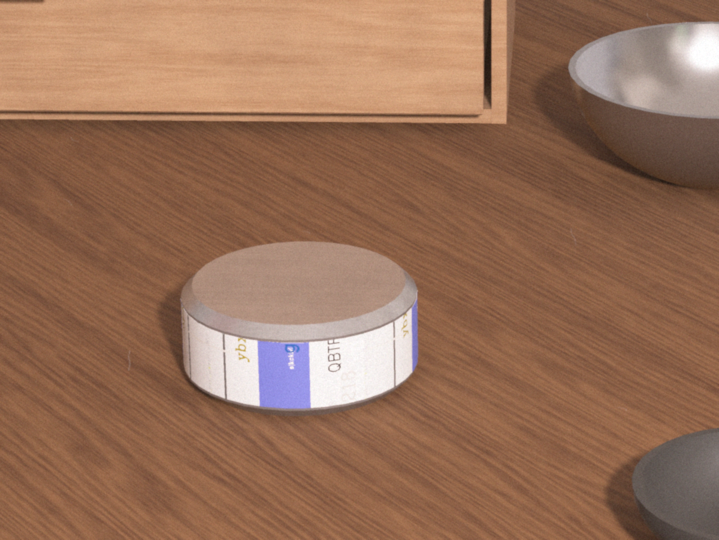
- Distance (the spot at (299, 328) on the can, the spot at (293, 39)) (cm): 29.6
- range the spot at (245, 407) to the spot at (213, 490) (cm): 5.8
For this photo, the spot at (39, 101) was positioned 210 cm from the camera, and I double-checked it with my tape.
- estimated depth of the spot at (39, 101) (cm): 210
